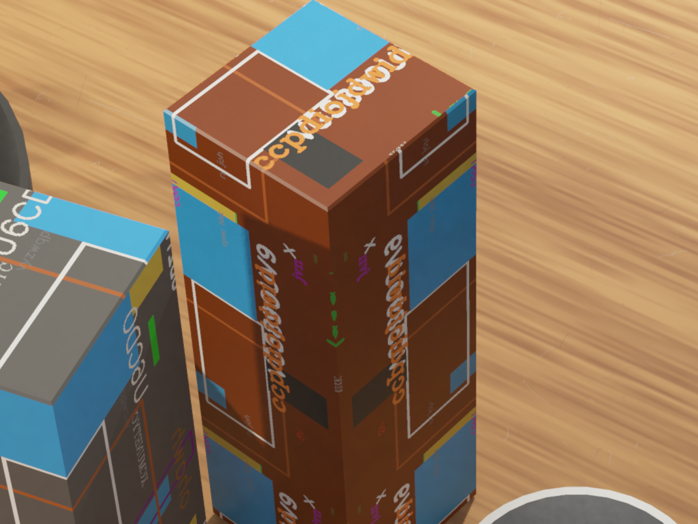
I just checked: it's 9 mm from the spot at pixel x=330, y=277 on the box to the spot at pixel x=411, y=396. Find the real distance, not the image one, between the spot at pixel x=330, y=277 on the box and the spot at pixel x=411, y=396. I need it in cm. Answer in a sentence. That 9 mm doesn't fit this picture. I'd estimate 9 centimetres.
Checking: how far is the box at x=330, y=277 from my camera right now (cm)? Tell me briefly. 73 centimetres or so.
